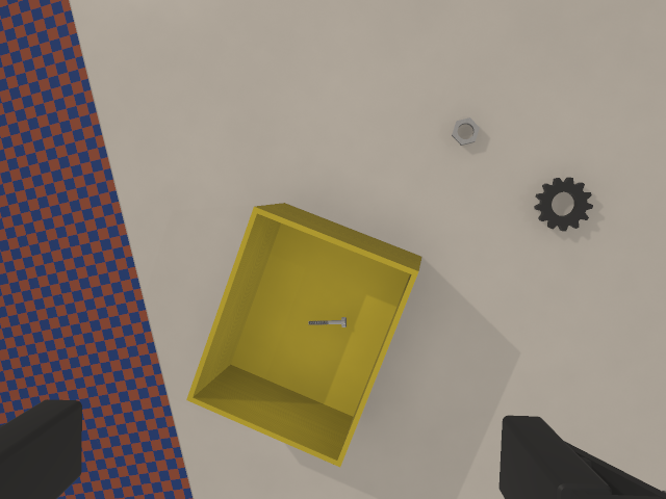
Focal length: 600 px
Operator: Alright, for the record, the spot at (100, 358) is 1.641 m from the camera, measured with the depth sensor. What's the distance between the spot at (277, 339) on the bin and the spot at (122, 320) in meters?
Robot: 1.133
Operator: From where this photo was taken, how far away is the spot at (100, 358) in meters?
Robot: 1.641
